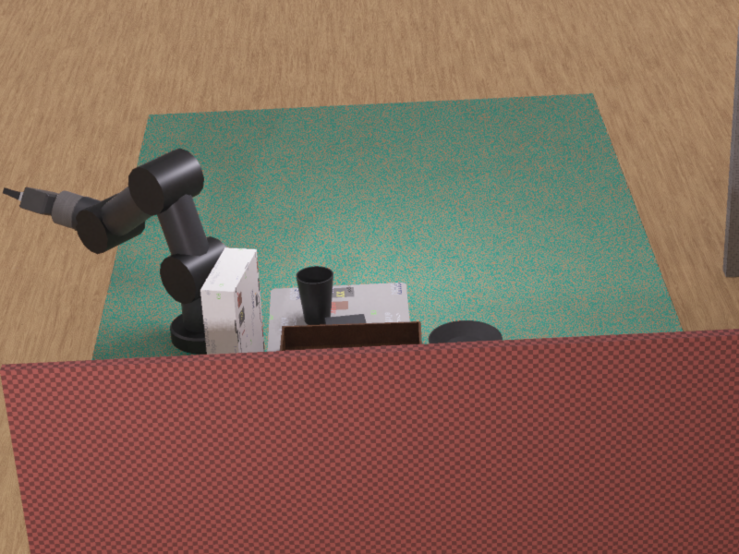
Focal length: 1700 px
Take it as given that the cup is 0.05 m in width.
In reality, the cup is 0.05 m wide.
